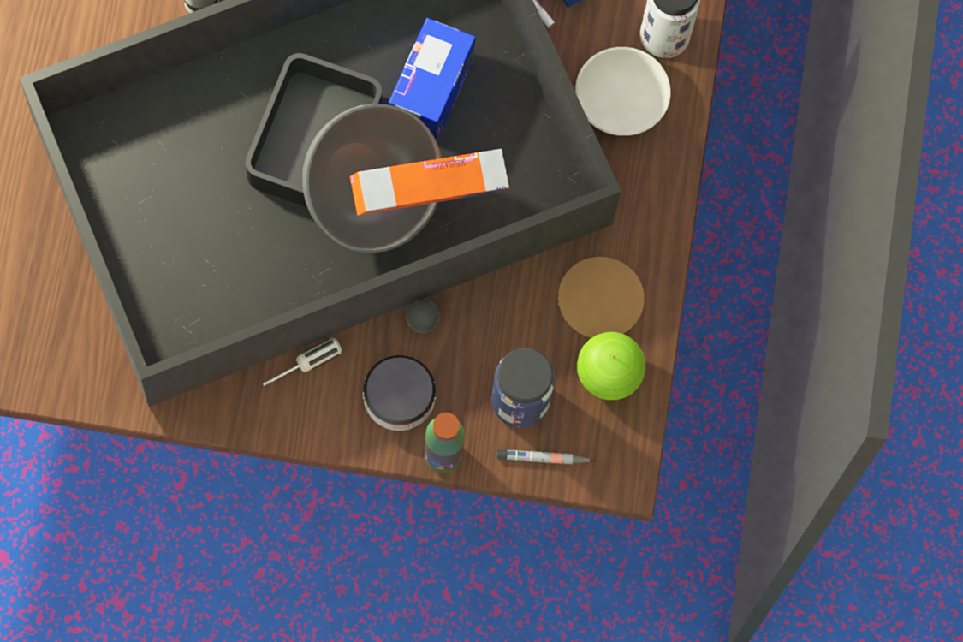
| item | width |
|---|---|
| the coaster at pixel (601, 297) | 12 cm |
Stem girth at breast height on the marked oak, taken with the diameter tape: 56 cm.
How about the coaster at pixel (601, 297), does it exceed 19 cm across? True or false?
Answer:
false
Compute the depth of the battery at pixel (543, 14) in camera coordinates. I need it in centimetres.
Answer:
419
